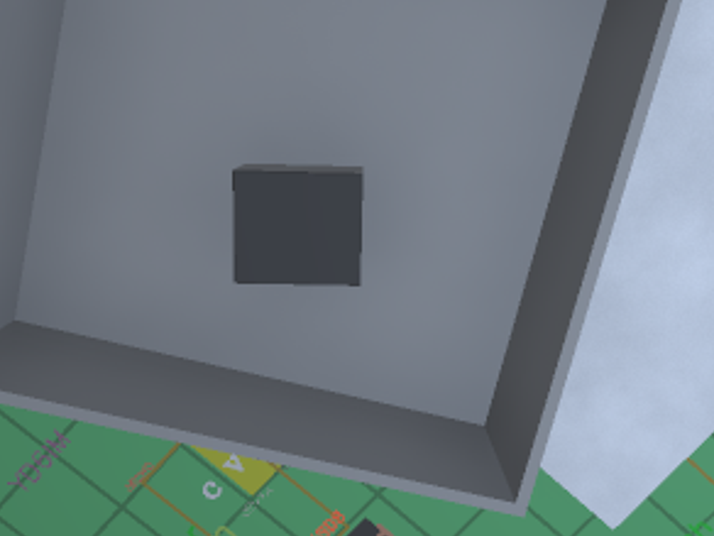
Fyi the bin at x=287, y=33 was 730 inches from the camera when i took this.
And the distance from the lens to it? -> About 12.6 inches, going by the photo. Is 730 inches a typo?
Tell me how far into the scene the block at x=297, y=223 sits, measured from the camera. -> 11.6 inches
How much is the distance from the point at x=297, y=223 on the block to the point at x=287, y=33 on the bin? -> 3 inches
